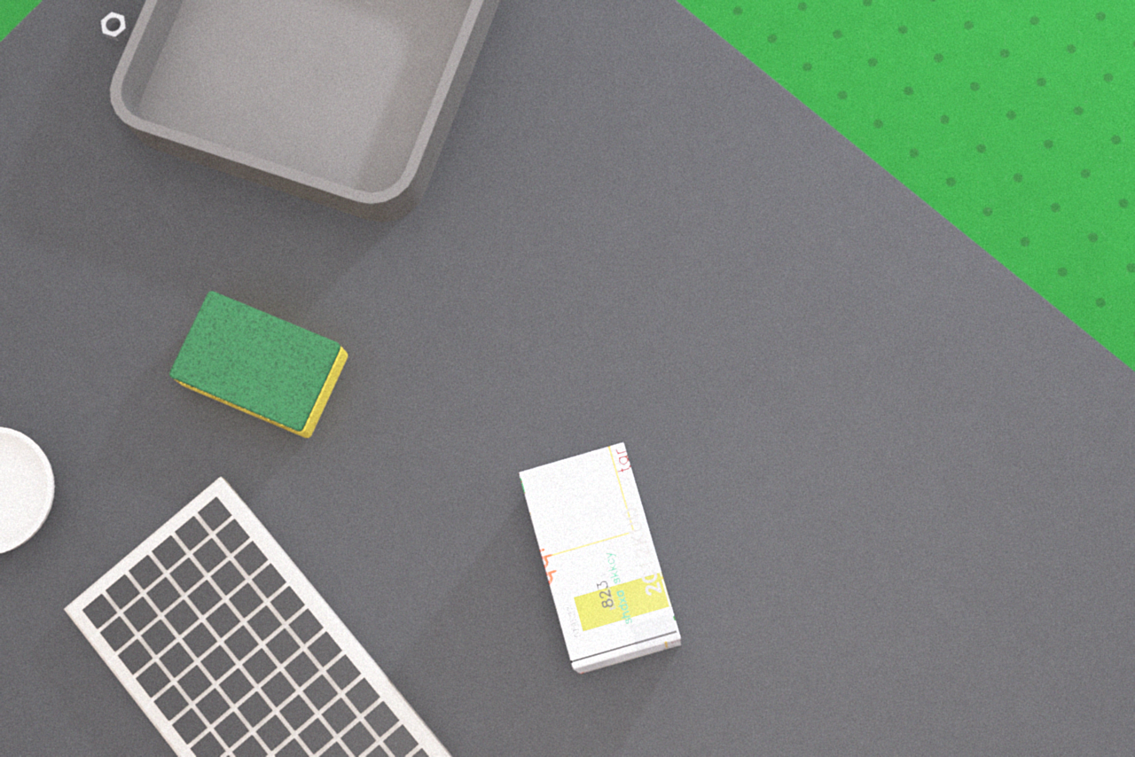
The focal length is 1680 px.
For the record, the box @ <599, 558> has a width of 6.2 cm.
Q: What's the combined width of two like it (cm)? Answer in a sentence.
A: That would be 12.4 cm.
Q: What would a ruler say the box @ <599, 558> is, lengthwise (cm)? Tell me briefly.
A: 11.9 cm.
